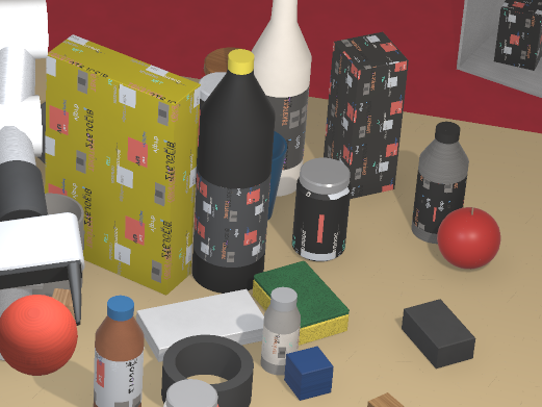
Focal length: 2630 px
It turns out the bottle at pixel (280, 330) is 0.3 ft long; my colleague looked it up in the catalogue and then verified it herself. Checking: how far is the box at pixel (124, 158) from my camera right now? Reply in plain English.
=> It's 8.7 ft away.
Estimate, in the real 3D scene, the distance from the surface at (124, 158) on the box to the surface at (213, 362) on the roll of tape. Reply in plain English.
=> It comes to 0.7 ft.
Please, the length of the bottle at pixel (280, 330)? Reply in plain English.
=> 0.3 ft.
